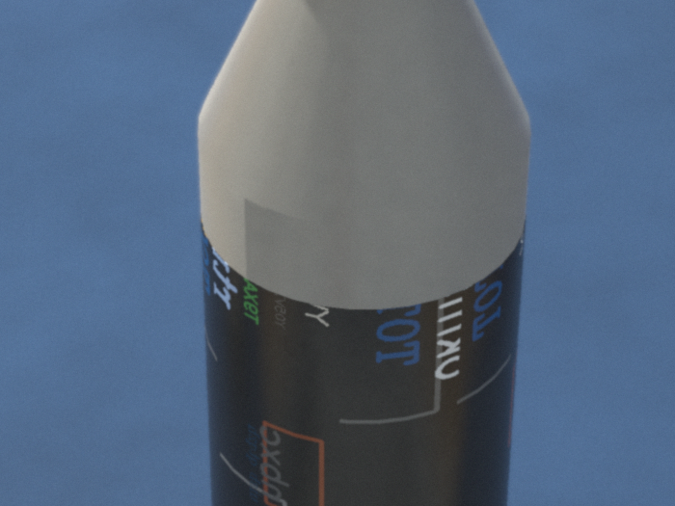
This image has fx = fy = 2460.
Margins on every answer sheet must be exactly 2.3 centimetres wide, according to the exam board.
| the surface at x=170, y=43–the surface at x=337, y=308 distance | 26.5 centimetres |
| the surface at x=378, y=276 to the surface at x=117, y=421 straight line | 15.3 centimetres |
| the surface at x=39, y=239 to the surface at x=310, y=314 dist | 19.6 centimetres |
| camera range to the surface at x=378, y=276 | 40.4 centimetres |
